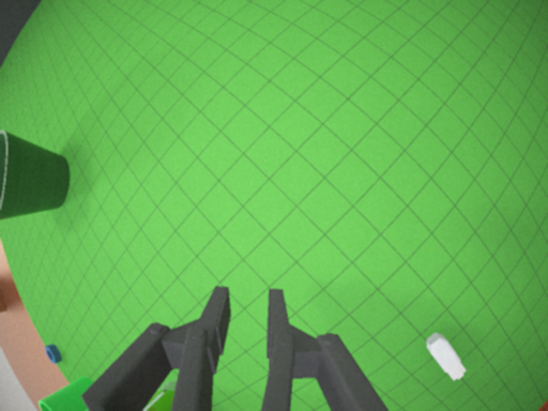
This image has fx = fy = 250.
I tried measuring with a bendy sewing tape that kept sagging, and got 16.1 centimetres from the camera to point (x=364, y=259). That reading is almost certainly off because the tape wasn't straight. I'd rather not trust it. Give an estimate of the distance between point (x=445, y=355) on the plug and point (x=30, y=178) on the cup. about 36.4 centimetres
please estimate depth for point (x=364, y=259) about 15.2 centimetres
